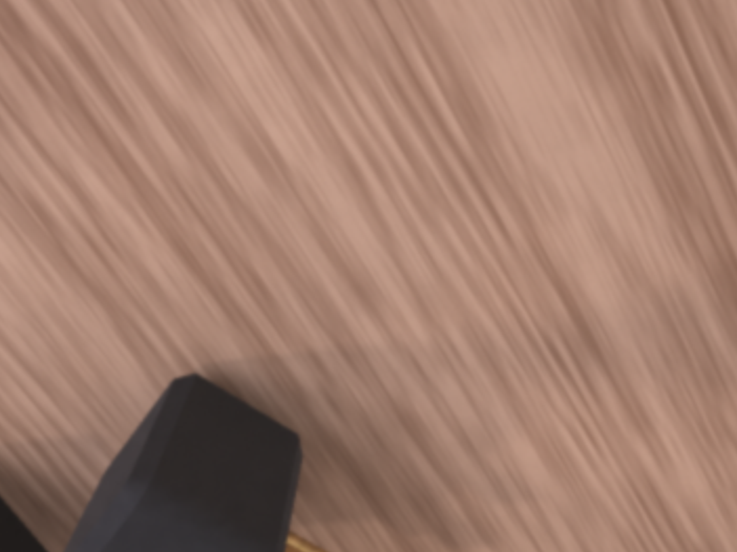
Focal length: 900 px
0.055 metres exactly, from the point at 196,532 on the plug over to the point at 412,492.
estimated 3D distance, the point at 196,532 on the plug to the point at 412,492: 0.055 metres
